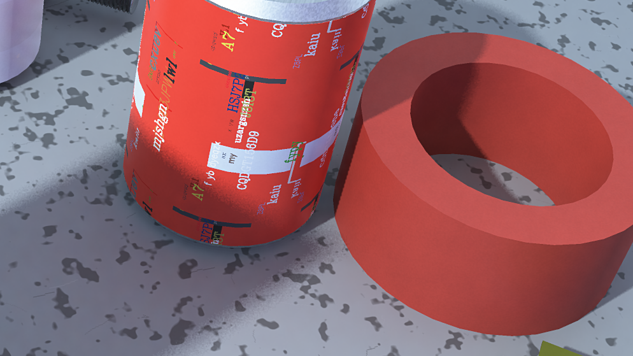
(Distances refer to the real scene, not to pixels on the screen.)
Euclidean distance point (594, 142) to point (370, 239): 0.096 meters
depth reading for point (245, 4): 0.426 meters
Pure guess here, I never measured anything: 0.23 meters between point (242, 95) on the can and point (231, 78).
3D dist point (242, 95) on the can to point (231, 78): 0.008 meters
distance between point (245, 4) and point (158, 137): 0.07 meters
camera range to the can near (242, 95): 0.447 meters
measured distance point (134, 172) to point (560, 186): 0.168 meters
